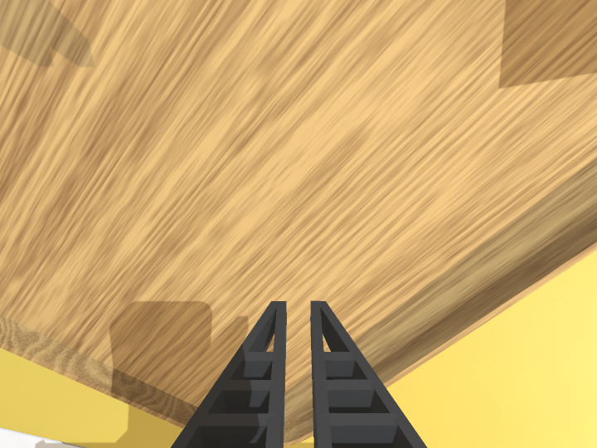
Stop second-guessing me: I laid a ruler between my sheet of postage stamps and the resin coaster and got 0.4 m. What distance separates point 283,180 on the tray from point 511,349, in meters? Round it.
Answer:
roughly 0.13 m
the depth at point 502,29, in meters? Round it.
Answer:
roughly 0.11 m
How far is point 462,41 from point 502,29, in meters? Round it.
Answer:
roughly 0.01 m
